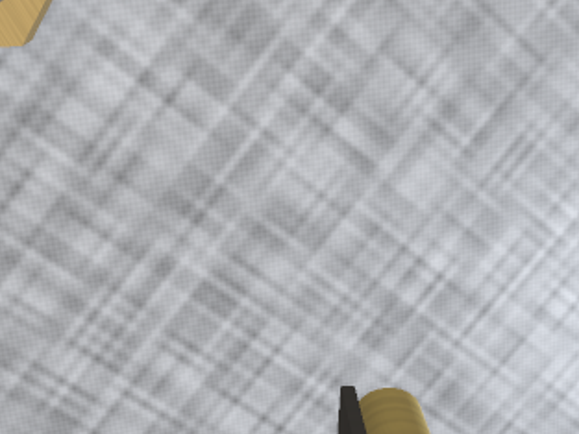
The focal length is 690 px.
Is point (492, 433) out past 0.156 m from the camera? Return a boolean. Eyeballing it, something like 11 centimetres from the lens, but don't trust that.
True.

